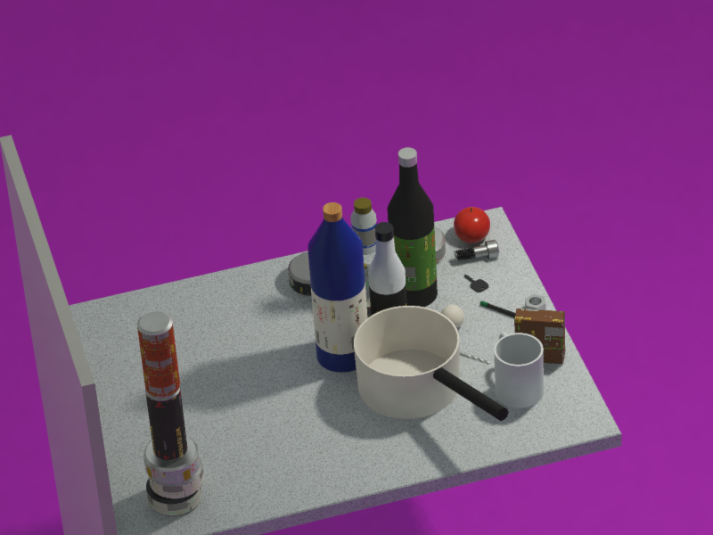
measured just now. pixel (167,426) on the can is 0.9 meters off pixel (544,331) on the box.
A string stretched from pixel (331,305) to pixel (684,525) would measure 1.5 meters.
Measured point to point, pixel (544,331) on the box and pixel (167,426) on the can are 0.9 meters apart.
